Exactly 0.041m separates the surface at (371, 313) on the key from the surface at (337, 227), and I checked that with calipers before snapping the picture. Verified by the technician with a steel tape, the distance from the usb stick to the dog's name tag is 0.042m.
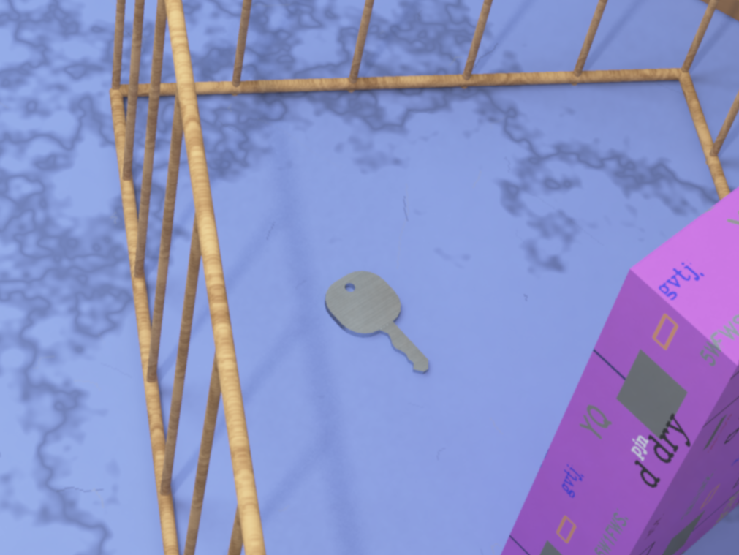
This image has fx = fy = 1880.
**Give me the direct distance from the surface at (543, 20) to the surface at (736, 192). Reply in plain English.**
It comes to 0.28m.

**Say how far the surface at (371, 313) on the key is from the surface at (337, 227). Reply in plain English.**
Using the given value, 0.041m.

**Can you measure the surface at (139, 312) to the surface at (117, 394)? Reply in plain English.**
Straight line: 0.031m.

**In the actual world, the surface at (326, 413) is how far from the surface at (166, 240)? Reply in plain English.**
I get 0.106m.

